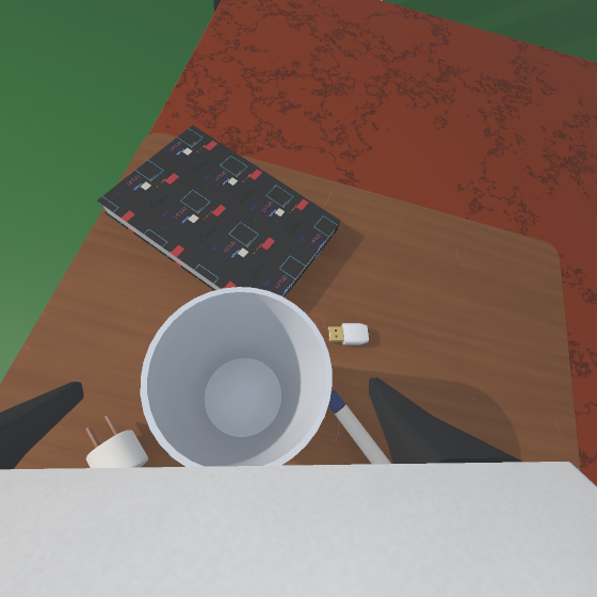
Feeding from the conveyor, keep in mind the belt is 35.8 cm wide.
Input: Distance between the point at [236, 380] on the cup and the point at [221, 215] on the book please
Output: 14.3 cm
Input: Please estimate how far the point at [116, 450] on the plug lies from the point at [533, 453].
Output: 31.3 cm
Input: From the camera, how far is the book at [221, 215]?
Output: 29.7 cm
